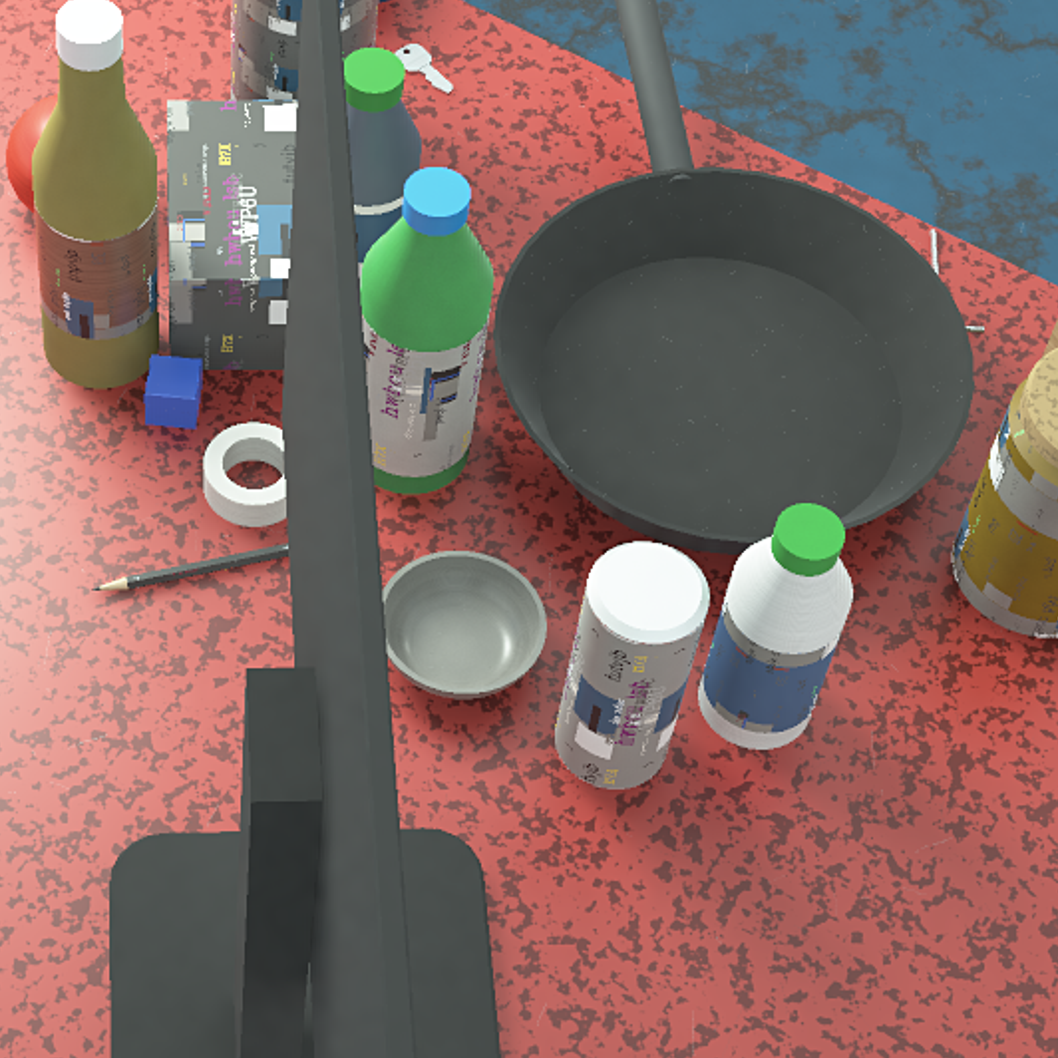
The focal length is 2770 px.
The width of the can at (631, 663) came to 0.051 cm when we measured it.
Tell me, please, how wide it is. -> Roughly 0.051 meters. The 0.051 cm figure must have the wrong number or unit.
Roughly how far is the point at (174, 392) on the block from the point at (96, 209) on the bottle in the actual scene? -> 0.119 meters
